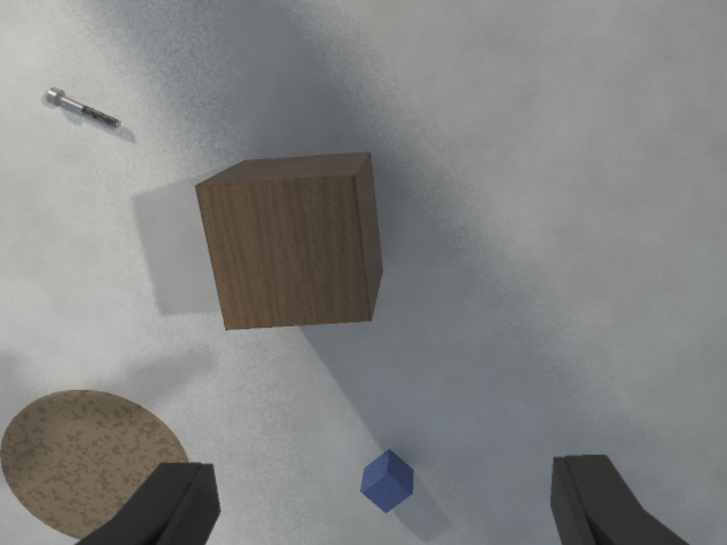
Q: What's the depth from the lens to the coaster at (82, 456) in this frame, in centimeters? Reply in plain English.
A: The coaster at (82, 456) sits about 33.2 cm away.
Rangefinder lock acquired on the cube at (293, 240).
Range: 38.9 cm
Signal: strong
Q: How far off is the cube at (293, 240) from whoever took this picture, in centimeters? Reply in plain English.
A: That's given as 38.9 cm.
